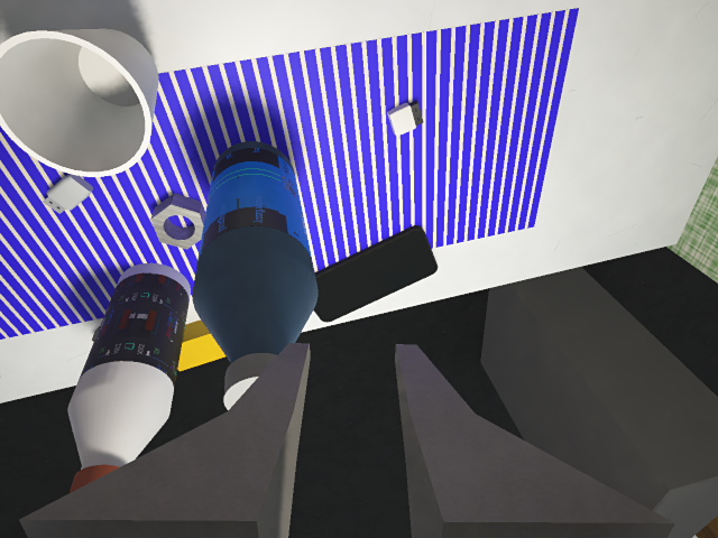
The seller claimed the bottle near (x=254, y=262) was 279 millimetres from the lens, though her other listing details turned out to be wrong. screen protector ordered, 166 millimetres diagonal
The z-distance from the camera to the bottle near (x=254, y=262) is 207 millimetres.
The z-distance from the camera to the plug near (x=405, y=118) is 333 millimetres.
